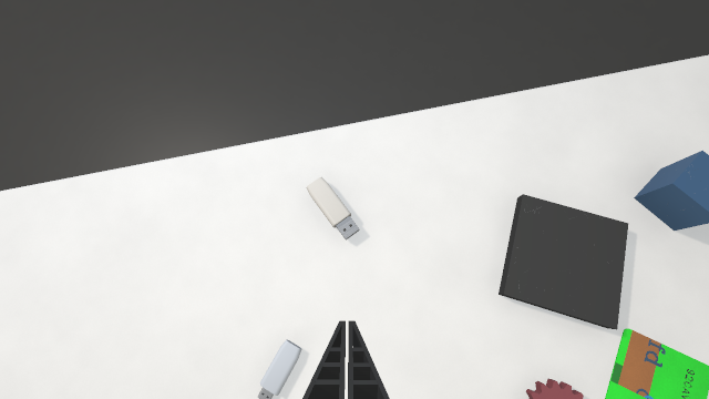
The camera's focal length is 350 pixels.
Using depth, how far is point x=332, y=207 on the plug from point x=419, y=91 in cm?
102.6 cm
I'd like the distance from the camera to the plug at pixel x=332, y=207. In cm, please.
24.2 cm
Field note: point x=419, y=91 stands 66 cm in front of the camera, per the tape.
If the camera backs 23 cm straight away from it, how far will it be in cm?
89 cm
